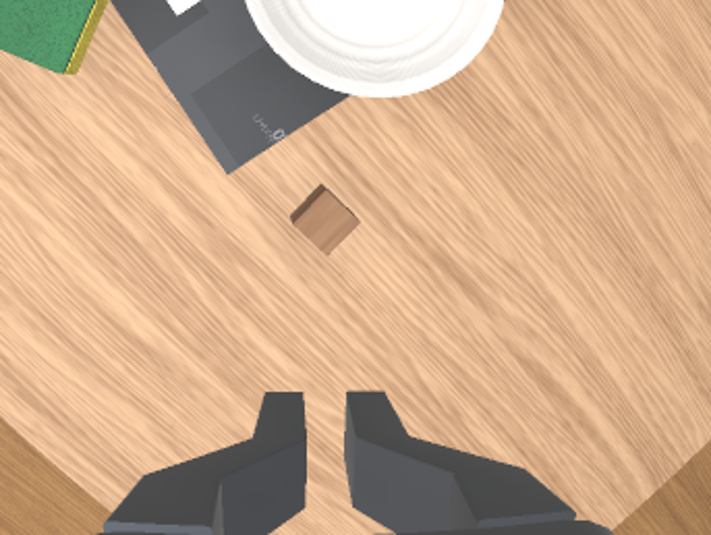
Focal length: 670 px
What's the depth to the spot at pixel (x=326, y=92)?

roughly 408 millimetres

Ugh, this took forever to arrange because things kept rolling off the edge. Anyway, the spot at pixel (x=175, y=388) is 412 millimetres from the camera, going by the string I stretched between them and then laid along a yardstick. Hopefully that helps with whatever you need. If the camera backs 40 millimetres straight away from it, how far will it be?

452 millimetres

